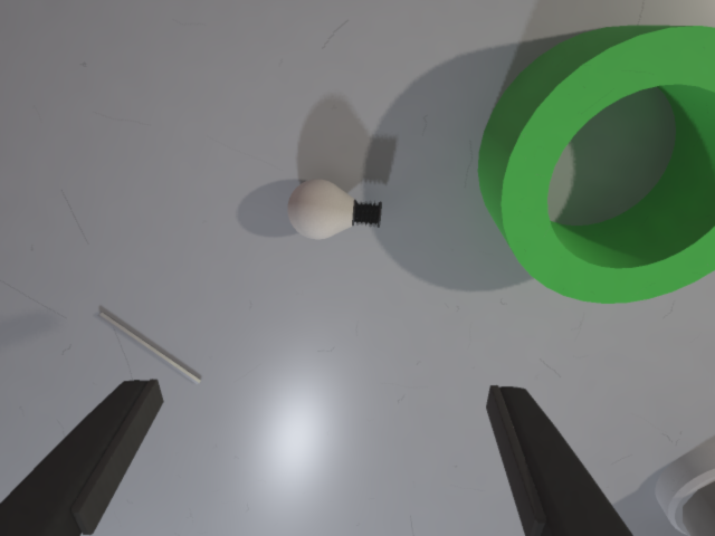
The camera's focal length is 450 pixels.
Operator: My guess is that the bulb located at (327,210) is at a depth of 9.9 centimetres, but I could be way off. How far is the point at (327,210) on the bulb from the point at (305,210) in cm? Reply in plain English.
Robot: From the point at (327,210) on the bulb to the point at (305,210) it is 1.1 centimetres.
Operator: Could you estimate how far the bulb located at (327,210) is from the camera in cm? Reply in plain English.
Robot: Relative to the camera, the bulb located at (327,210) sits at a depth of 21.1 centimetres.
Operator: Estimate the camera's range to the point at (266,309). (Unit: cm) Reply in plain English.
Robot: The distance between the lens and the point at (266,309) is 27.3 centimetres.
